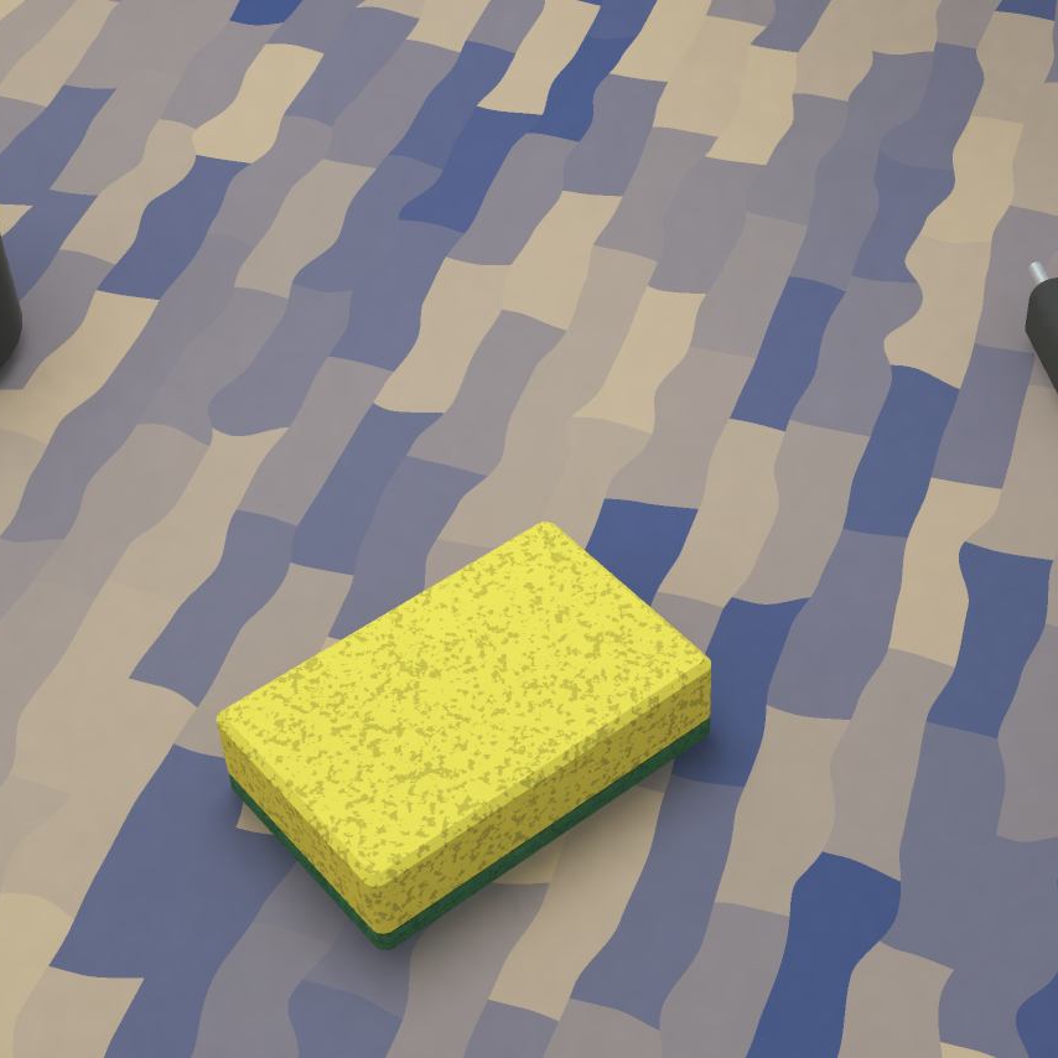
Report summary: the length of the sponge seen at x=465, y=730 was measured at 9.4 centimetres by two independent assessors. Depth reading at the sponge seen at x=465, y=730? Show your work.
Actual size: about 9.4 cm, as given
Endpoints: (284, 845), (643, 602)
Size in the image = sqrt((643 - 284)^2 + (845 - 602)^2) = 434 px
Focal length: about 2230 px
Distance from the camera = focal length * actual size / size in the image = 2230 * 9.4 / 434 = 48.3 cm
